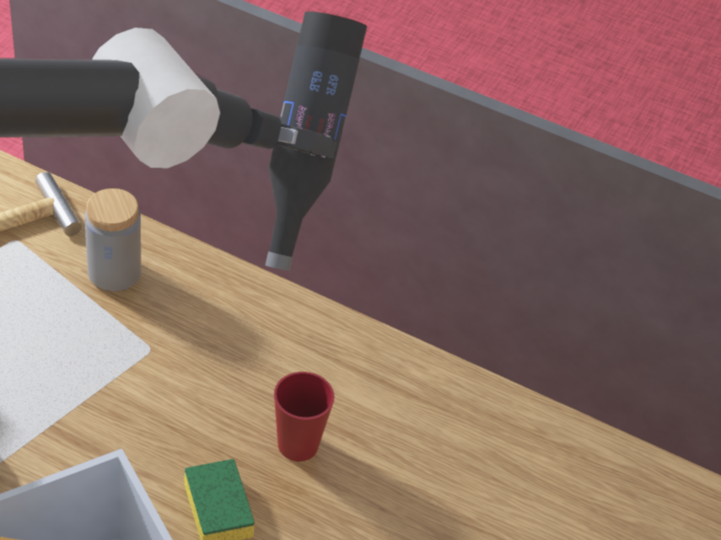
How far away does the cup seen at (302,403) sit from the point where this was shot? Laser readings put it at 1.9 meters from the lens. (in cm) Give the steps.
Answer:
Depth = 190.0 cm (your figure)
So the depth is 190.0 cm.
